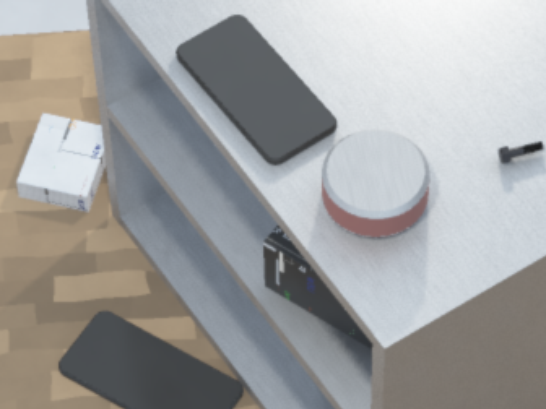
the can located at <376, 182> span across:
0.3 feet
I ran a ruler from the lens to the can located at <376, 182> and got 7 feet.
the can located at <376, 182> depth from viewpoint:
7 feet
